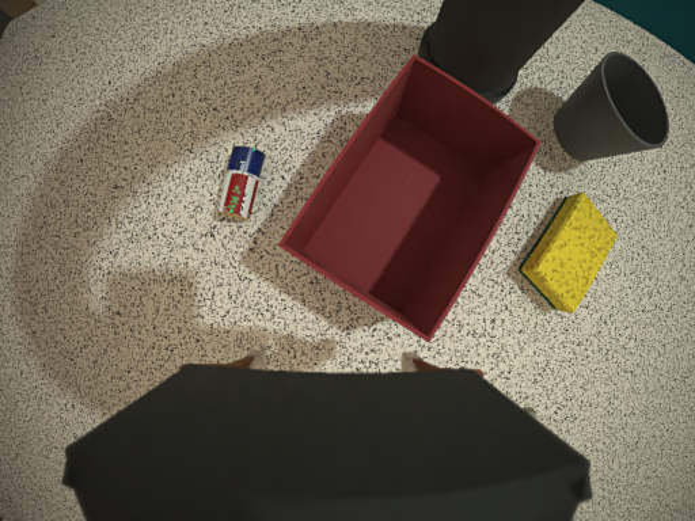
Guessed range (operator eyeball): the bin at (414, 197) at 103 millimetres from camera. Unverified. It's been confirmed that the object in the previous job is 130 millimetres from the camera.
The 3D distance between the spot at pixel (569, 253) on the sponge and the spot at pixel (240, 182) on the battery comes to 252 millimetres.
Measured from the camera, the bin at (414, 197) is 244 millimetres away.
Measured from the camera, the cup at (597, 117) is 182 millimetres away.
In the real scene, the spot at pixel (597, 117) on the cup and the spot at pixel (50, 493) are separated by 718 millimetres, point to point.
